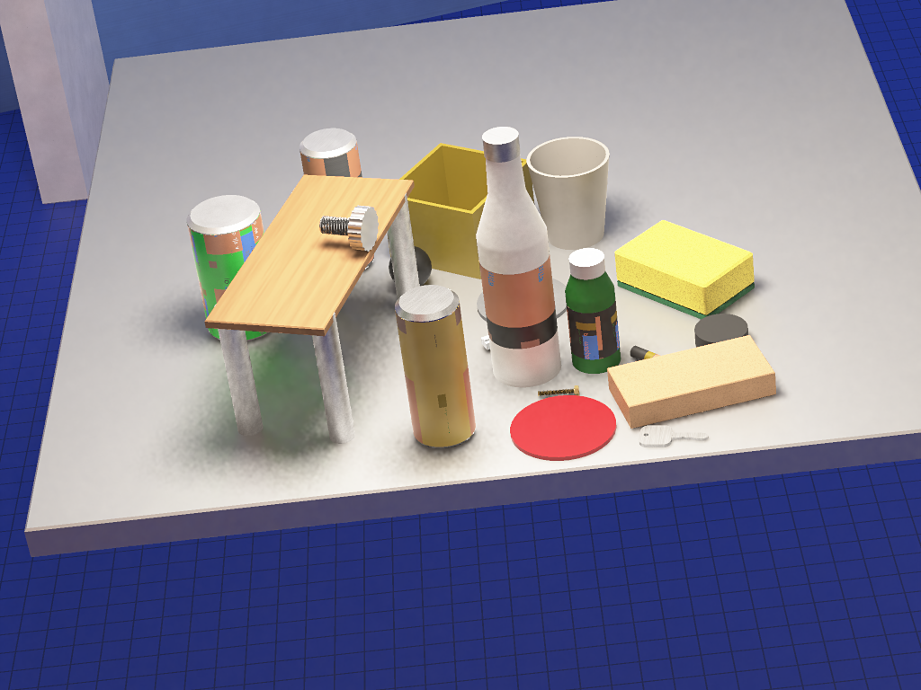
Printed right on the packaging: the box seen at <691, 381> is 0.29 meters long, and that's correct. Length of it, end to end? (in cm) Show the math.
Actual span = 29.0 cm (as stated)
Answer: 29.0 cm
